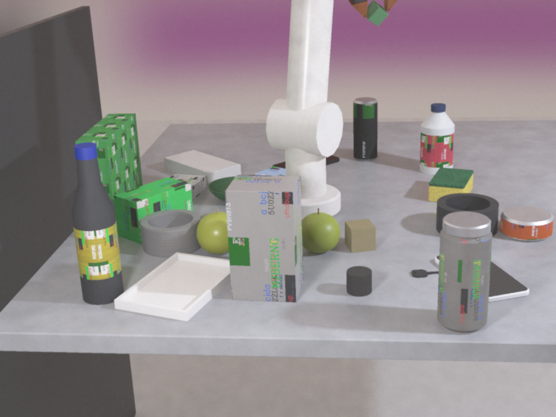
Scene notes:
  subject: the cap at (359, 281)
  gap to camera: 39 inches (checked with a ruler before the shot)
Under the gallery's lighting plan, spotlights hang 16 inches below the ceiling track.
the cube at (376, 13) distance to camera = 53.9 inches
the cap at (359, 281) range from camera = 39 inches
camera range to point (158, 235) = 44.2 inches
